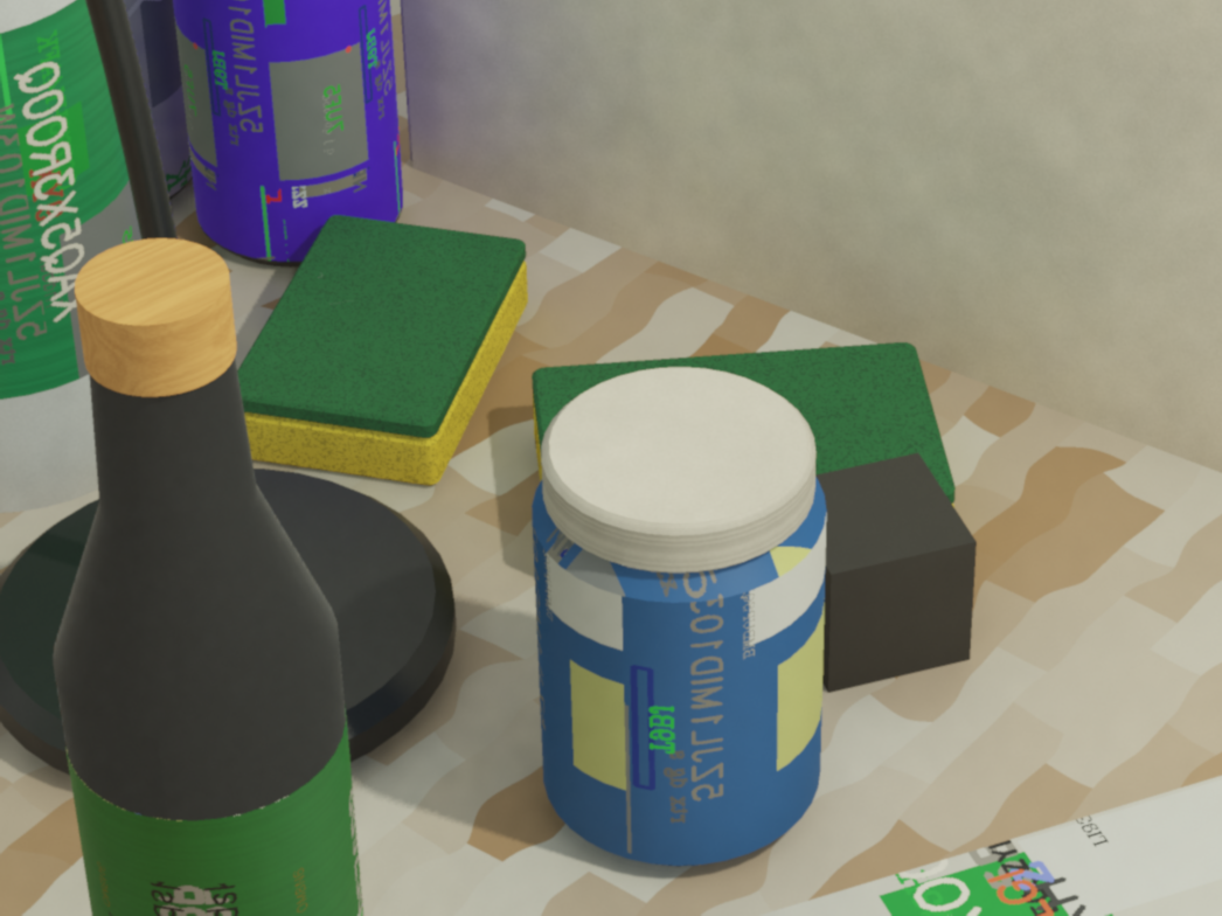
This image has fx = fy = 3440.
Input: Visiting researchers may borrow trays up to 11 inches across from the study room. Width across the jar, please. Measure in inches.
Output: Somewhere near 2.8 inches.
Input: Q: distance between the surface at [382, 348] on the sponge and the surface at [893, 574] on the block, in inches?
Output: Somewhere around 7.4 inches.
